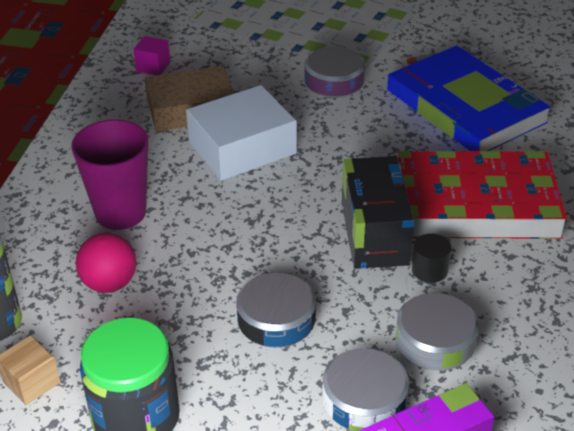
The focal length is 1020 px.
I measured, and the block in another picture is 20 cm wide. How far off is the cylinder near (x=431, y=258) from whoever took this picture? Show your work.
Physical size ≈ 4.1 cm
Edge pixels: (412, 256), (449, 260)
Size in the image = √((449 - 412)² + (260 - 256)²) = 37 px
Depth = focal length × physical size / size in the image = 1020 × 4.1 / 37 = 113.0 cm
